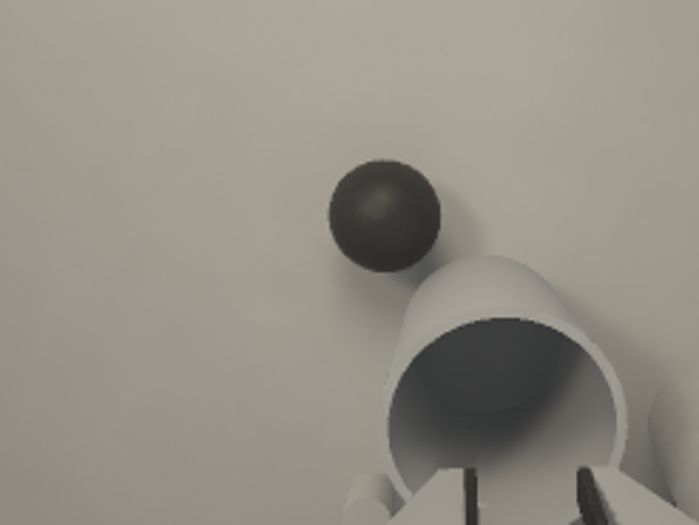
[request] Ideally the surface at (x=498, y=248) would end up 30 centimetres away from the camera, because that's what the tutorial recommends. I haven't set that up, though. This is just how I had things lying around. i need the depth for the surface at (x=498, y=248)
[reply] around 31.3 centimetres
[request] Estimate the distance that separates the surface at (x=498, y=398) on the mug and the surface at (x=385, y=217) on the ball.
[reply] around 9.9 centimetres
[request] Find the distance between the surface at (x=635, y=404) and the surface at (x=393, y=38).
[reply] around 18.2 centimetres
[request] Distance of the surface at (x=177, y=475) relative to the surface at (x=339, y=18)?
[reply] around 20.5 centimetres
